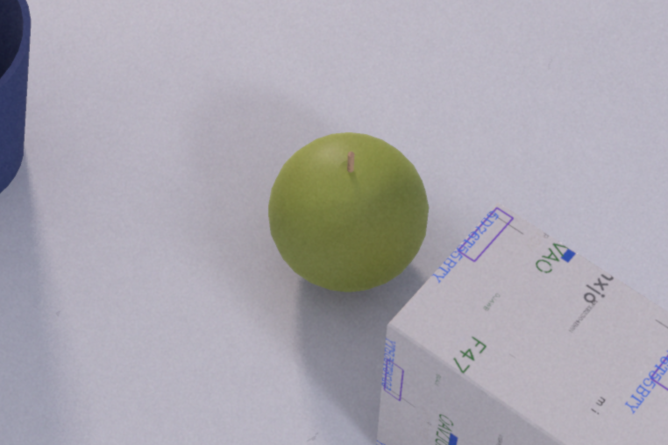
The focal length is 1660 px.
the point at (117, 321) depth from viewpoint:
0.662 meters
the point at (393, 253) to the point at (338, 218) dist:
0.027 meters
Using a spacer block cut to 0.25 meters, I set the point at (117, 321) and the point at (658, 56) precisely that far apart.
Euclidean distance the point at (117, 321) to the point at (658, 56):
0.25 meters
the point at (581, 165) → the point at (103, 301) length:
0.194 meters
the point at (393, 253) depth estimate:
0.587 meters
